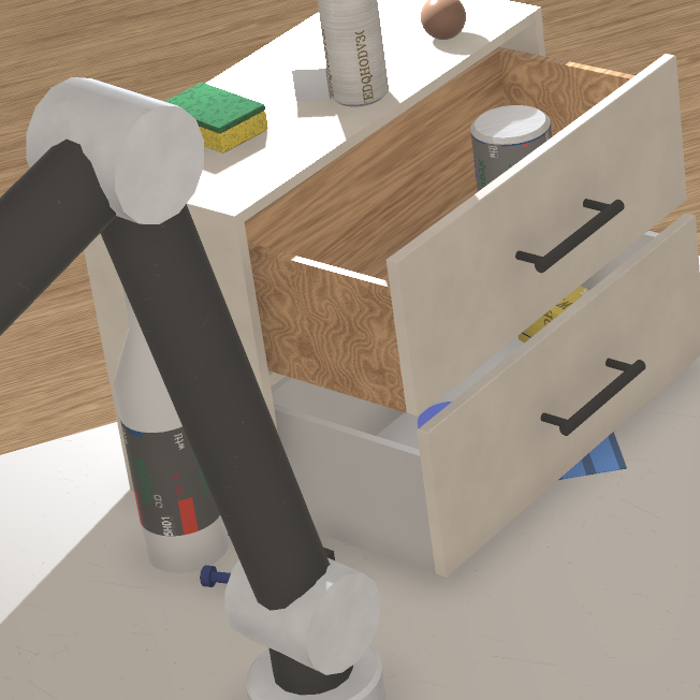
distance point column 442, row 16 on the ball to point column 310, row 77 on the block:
0.15 m.
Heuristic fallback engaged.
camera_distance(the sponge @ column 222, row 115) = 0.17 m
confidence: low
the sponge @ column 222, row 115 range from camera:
2.57 m.
